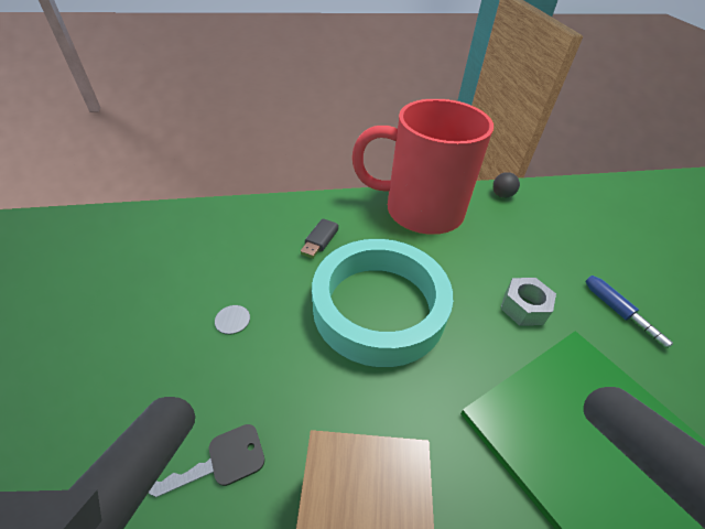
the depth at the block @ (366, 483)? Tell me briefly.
It's about 16.5 cm away.
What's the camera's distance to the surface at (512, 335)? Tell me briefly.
I'd say 28.3 cm.
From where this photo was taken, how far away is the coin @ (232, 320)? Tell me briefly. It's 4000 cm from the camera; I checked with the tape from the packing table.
I think there's been a mix-up: it looks like 28 cm, not 4000 cm.
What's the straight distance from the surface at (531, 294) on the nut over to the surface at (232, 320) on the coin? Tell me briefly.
The distance is about 22.5 cm.
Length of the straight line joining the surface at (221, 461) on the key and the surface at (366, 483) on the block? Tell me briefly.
Somewhere around 9.4 cm.
